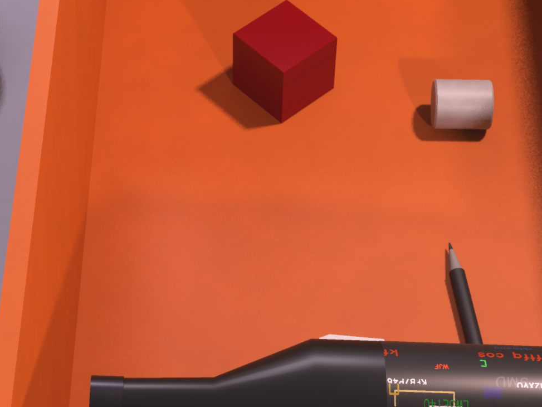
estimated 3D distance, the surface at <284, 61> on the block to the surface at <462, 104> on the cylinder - 4.9 in.
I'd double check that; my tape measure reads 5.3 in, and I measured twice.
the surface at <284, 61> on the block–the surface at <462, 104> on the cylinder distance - 5.3 in.
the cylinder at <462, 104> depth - 48.7 in.
